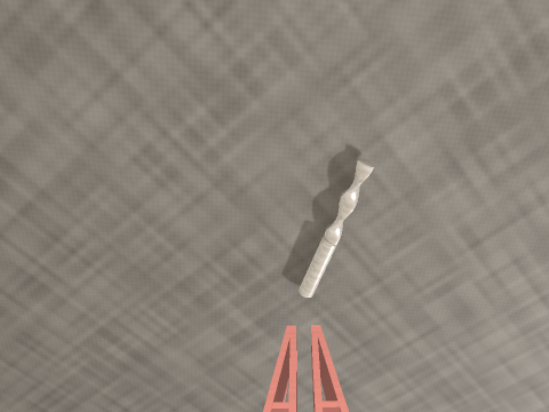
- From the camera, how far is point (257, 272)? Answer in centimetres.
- Approximately 21.3cm
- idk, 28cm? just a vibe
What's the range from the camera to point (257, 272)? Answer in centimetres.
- Approximately 21.3cm
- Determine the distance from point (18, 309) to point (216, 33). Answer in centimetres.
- Approximately 16.7cm
